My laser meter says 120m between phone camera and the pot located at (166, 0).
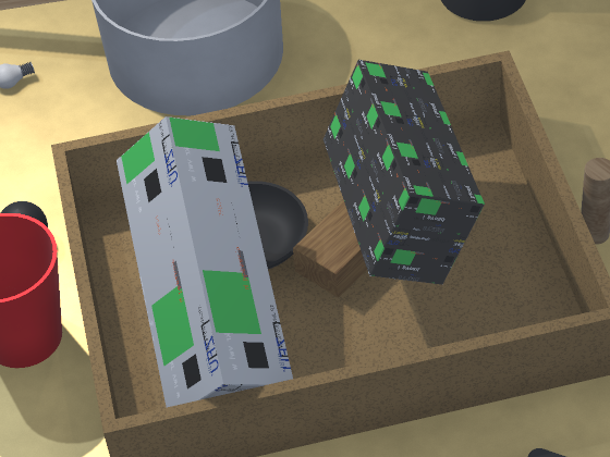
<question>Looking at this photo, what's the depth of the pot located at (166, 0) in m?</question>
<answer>That 120m doesn't fit this picture. I'd estimate 1.68m.</answer>
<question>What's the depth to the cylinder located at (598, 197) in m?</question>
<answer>1.4m</answer>
